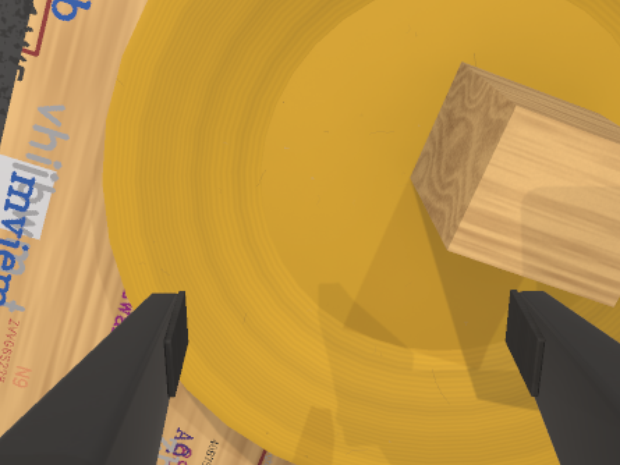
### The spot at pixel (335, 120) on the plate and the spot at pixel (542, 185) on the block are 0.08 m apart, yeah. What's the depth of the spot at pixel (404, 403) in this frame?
0.301 m

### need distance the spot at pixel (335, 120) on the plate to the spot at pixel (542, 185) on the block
0.08 m

